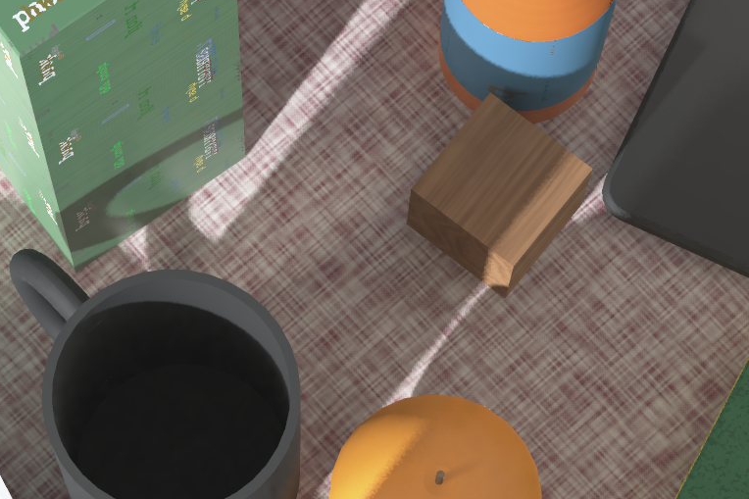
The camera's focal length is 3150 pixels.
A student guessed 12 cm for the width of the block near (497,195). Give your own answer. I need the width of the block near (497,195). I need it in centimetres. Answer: 5
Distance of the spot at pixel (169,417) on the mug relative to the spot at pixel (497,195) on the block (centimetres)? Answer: 13
